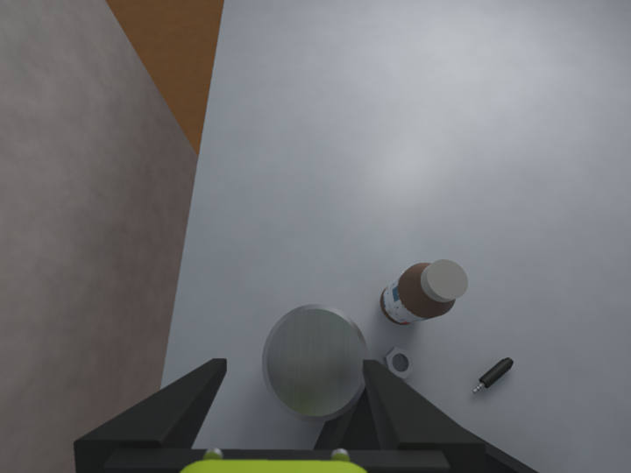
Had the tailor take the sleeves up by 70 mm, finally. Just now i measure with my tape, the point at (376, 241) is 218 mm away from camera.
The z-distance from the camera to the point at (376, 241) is 218 mm.
